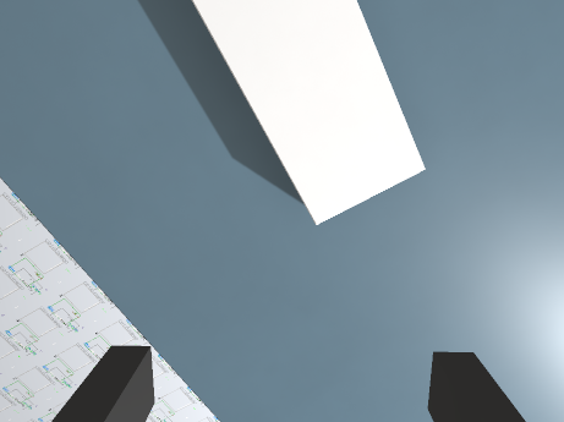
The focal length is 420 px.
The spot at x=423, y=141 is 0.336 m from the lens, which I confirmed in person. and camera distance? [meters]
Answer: 0.336 m
